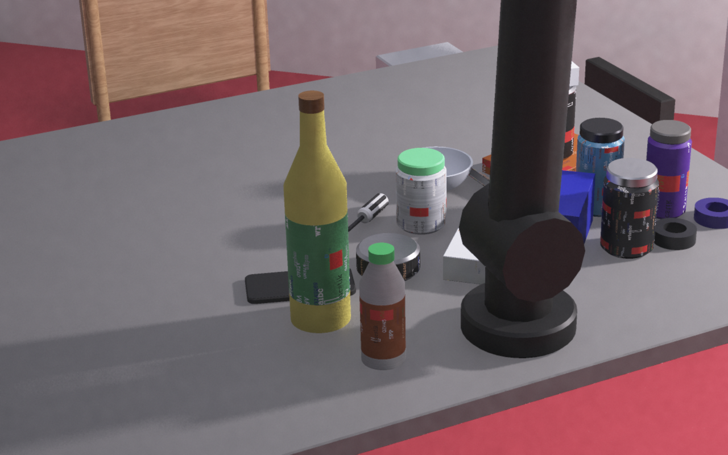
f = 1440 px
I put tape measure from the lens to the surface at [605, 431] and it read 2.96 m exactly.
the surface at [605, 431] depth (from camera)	2.96 m
